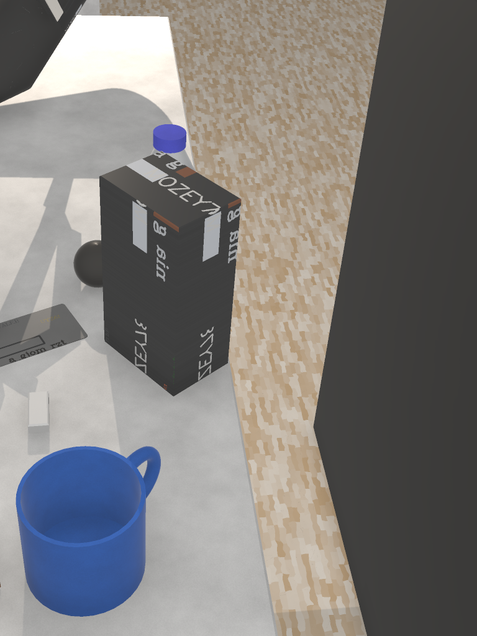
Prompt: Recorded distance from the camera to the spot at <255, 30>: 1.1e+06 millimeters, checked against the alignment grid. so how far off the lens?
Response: 1.1e+06 millimeters can't be right. It looks like about 3734 millimeters.

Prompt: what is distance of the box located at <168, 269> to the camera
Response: Roughly 707 millimeters

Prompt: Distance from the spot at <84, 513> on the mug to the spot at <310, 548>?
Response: Roughly 1202 millimeters

